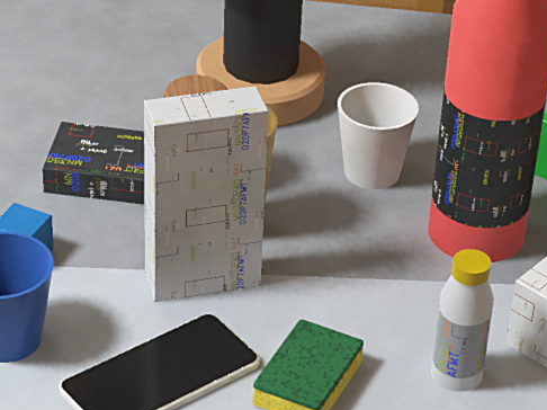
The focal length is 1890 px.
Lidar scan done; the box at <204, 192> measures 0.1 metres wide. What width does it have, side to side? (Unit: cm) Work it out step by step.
True size = 10.0 cm (given)
Answer: 10.0 cm
